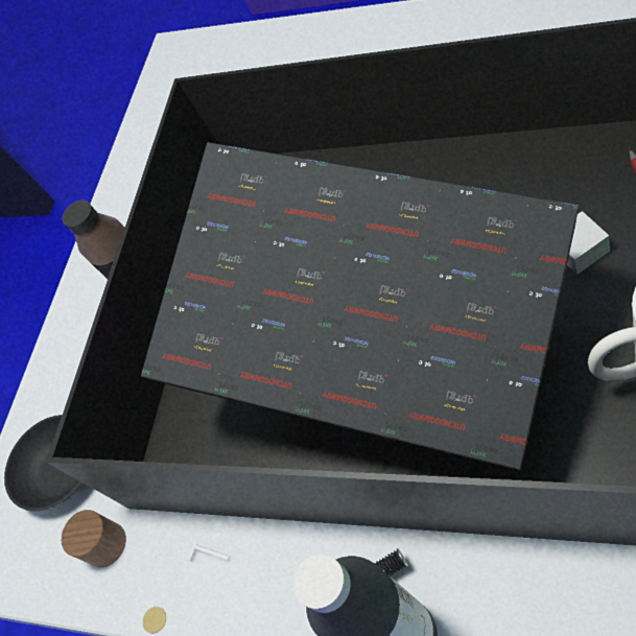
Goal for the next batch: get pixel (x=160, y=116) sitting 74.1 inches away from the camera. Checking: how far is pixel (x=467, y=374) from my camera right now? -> Approximately 23.1 inches.
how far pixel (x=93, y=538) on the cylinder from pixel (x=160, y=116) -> Approximately 20.6 inches.
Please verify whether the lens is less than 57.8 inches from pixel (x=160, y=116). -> Yes.
